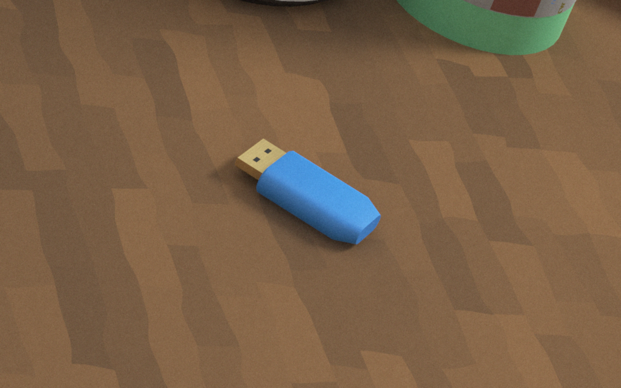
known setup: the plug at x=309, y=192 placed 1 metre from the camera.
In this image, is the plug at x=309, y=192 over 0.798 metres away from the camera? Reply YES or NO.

YES.

